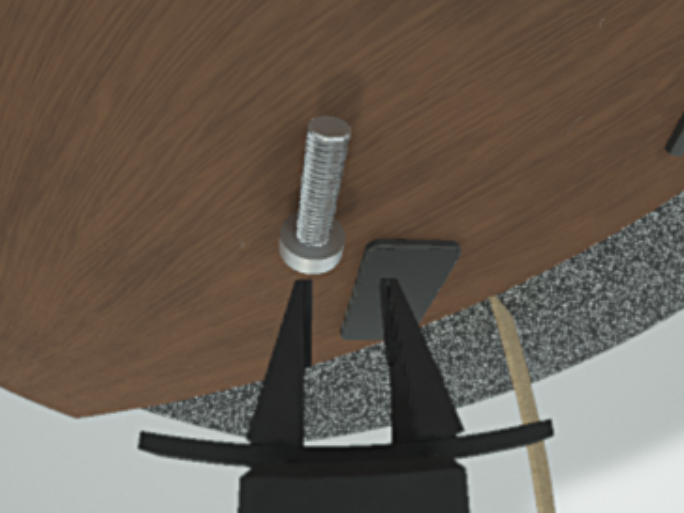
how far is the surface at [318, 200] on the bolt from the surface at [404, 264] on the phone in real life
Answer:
4.1 in
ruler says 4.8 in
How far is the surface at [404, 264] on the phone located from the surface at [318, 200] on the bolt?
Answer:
4.8 in
